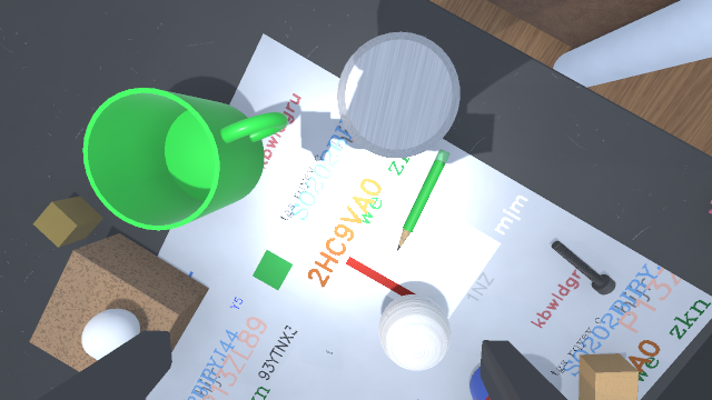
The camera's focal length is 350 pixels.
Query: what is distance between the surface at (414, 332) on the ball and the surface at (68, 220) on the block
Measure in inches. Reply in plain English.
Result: The segment joining the surface at (414, 332) on the ball and the surface at (68, 220) on the block has a length of 11.4 in.
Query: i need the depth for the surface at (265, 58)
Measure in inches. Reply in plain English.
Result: The camera depth at the surface at (265, 58) is 11 in.
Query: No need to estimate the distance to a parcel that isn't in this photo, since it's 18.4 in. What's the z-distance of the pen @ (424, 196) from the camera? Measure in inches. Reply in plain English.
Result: In camera coordinates, the pen @ (424, 196) has a depth of 11.1 in.
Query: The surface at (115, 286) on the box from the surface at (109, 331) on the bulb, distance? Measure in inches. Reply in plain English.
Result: The segment joining the surface at (115, 286) on the box and the surface at (109, 331) on the bulb has a length of 1.5 in.
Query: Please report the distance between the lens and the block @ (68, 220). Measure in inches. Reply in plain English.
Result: The block @ (68, 220) sits 11.4 in from the camera.
